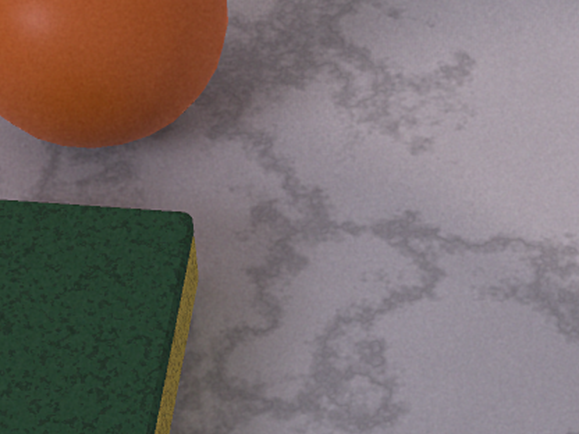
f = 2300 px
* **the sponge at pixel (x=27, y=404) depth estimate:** 540 millimeters.
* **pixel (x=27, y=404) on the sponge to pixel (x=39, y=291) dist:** 33 millimeters.
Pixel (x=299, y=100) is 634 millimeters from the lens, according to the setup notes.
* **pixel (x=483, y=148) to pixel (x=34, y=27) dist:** 127 millimeters.
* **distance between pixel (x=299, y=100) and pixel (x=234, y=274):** 63 millimeters.
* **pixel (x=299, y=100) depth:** 634 millimeters.
